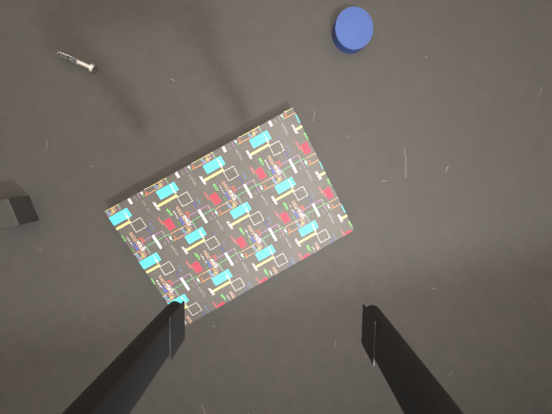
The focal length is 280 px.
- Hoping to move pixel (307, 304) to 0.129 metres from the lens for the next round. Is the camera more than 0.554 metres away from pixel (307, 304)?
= No.
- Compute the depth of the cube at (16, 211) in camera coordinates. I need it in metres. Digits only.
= 0.282
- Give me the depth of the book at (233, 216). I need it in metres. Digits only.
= 0.315
